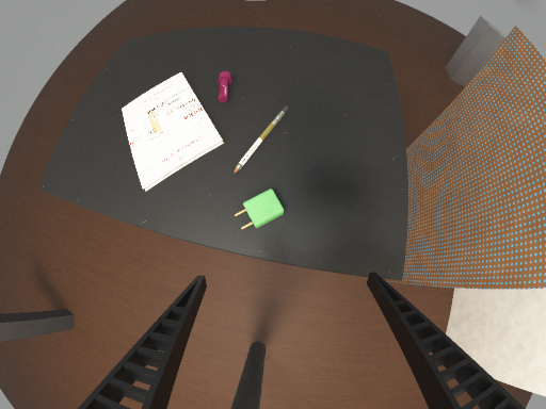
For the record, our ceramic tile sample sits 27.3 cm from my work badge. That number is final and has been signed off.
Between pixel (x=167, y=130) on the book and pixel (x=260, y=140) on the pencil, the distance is 15.7 cm.
